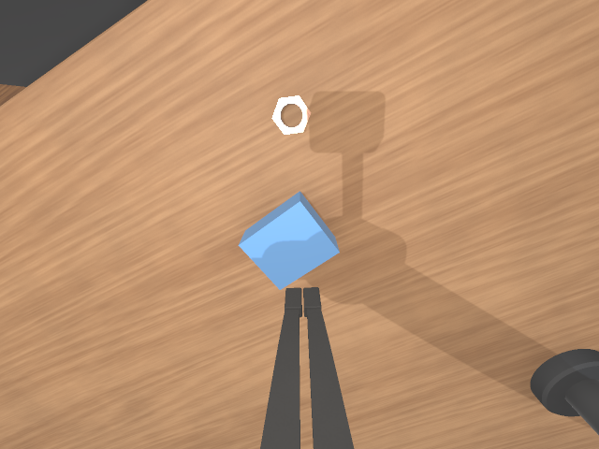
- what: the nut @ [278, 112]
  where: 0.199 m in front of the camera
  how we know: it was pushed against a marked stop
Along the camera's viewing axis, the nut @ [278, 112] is 0.199 m out.
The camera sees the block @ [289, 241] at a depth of 0.22 m.
